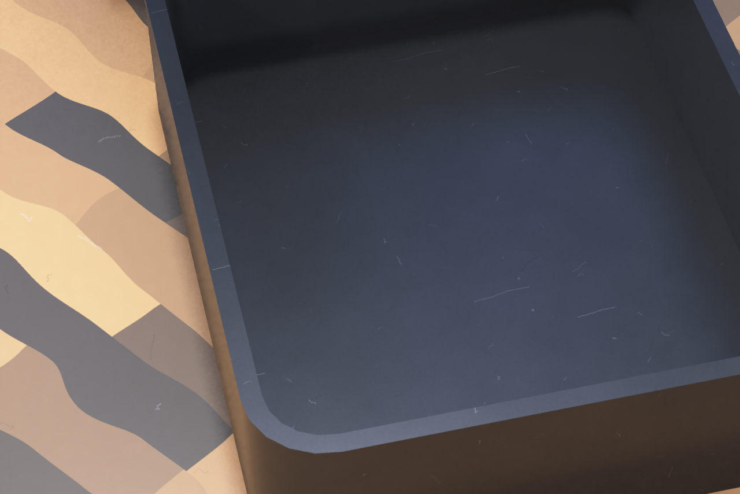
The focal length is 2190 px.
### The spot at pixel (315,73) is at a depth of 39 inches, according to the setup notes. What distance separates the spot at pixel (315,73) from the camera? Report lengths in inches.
39

